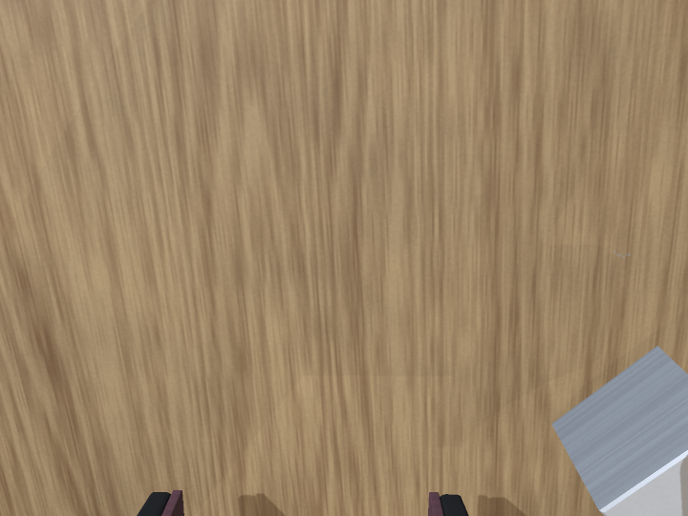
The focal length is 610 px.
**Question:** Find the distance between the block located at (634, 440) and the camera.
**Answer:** 0.139 m

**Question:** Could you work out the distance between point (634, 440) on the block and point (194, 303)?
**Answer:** 0.109 m

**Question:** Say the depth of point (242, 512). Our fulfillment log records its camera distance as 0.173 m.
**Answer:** 0.173 m

